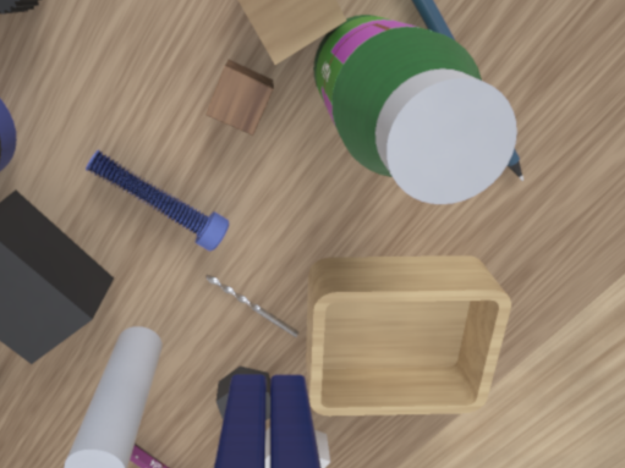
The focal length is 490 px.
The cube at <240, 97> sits 7.9 in from the camera.
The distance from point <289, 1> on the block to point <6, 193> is 6.6 in.
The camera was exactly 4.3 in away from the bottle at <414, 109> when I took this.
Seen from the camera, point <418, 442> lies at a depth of 13.2 in.
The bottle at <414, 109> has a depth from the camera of 4.3 in.
